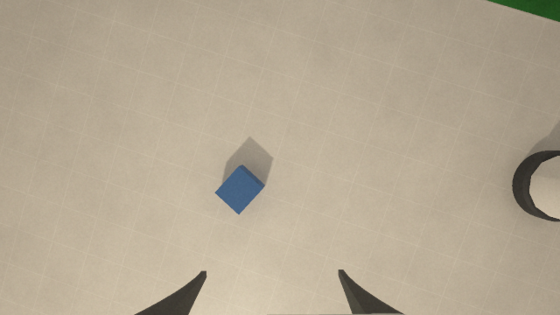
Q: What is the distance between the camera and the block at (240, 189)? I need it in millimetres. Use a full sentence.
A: Measured from the camera, the block at (240, 189) is 357 millimetres away.
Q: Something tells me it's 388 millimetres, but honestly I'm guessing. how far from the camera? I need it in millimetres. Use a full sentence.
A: The z-distance from the camera to the block at (240, 189) is 357 millimetres.
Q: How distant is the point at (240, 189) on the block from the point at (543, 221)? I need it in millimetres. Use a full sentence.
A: In the real scene, the point at (240, 189) on the block and the point at (543, 221) are separated by 403 millimetres, point to point.
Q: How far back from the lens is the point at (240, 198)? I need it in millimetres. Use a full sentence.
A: The point at (240, 198) sits 357 millimetres from the camera.
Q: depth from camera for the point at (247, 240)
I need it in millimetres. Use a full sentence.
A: The point at (247, 240) sits 389 millimetres from the camera.
